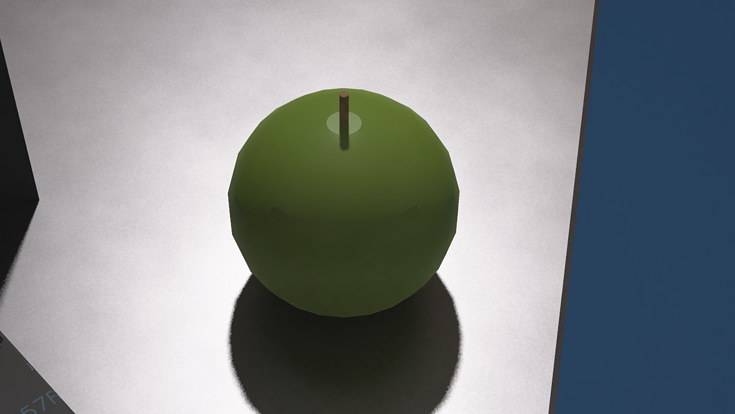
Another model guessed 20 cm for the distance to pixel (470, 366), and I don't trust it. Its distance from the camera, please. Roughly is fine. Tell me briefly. Estimated at 36 cm.
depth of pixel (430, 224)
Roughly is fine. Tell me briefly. Roughly 34 cm from the viewpoint.
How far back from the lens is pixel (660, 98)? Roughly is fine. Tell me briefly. The camera is 169 cm from pixel (660, 98).
